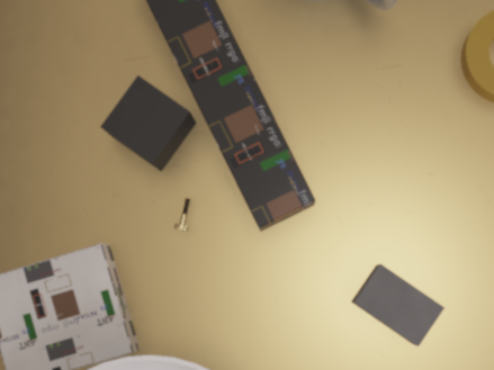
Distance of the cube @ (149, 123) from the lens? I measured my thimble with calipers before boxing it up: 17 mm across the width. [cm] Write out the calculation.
True span ≈ 5.0 cm
Opposite edges: (118, 101), (180, 145)
Span in the image = √((180 − 118)² + (145 − 101)²) = 76 px
Focal length ≈ 940 px
Depth = focal length × true span ÷ span in the image = 940 × 5.0 ÷ 76 = 61.8 cm
